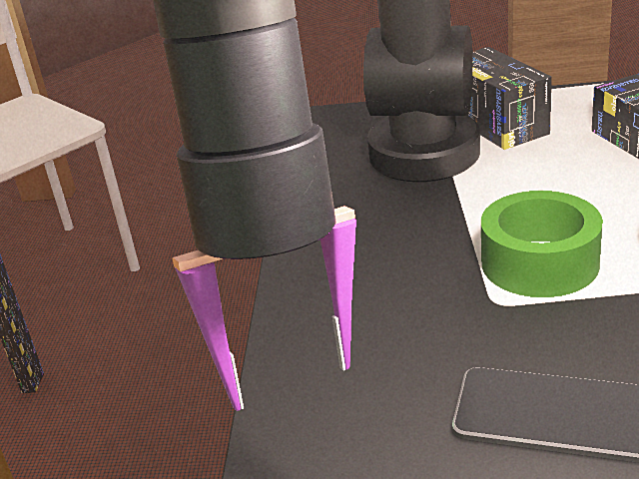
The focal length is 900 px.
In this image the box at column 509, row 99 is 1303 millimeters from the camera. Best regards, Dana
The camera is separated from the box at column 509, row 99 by 1303 millimeters.
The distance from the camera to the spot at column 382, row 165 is 1304 millimeters.
